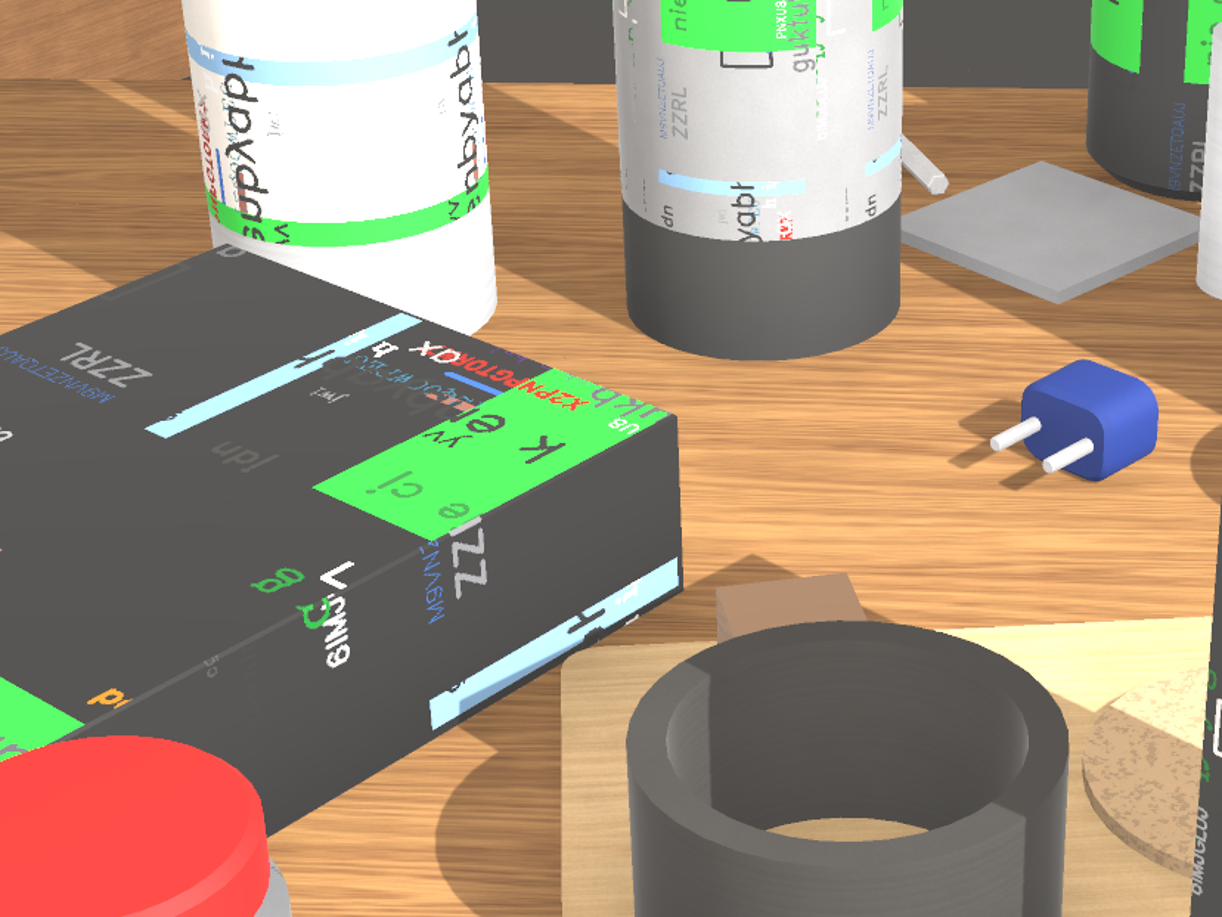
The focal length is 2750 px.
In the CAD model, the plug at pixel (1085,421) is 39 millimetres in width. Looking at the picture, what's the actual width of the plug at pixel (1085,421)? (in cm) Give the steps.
Real span = 3.9 cm, as given
There's nothing to calculate: the width is 3.9 cm.
